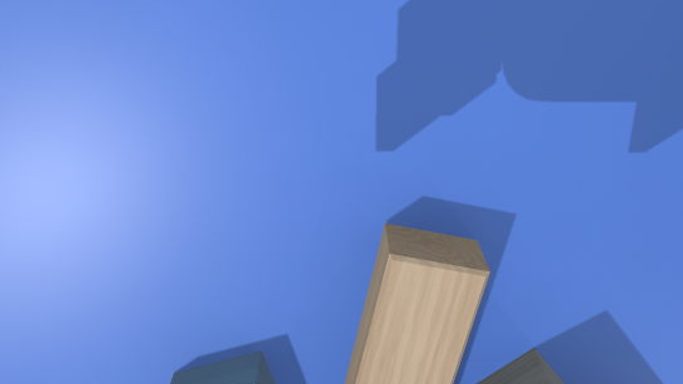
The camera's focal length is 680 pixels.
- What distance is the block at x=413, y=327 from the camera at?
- 19.3 cm
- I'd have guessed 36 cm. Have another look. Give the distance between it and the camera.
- 19.3 cm
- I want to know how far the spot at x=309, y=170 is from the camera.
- 19.7 cm
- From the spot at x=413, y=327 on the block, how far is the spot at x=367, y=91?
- 6.8 cm
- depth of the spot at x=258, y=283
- 21.2 cm
